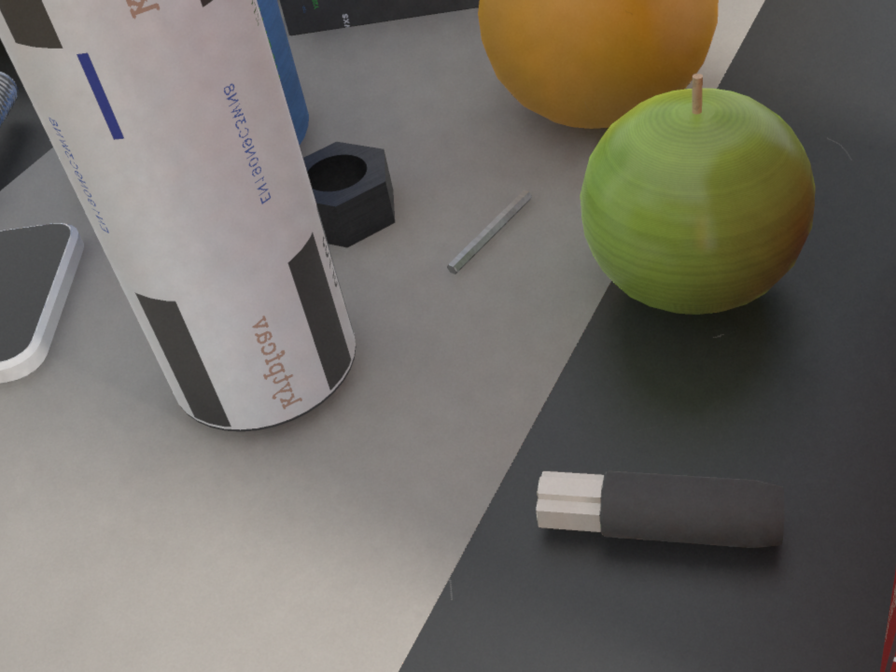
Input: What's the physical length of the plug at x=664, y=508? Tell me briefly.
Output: That's around 0.055 m.
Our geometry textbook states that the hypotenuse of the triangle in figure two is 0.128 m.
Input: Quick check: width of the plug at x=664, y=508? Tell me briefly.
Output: Just about 0.015 m.
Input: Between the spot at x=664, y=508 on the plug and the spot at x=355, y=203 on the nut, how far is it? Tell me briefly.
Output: It's about 0.148 m.
